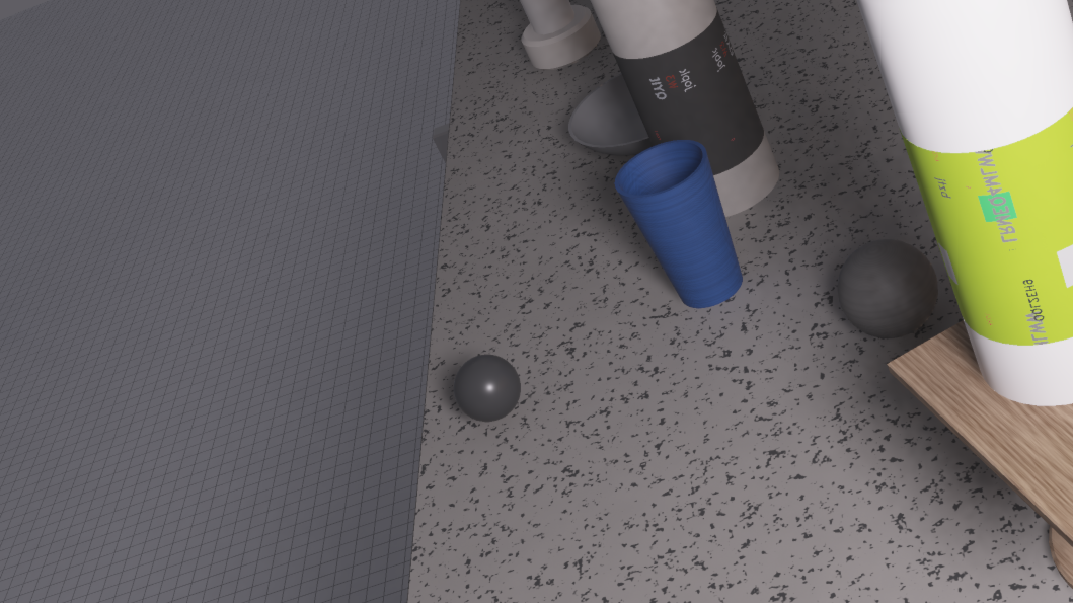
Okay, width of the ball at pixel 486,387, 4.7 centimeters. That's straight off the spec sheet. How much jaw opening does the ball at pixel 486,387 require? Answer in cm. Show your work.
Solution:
True size ≈ 4.7 cm, as given
No estimate is needed, so the answer is 4.7 cm.
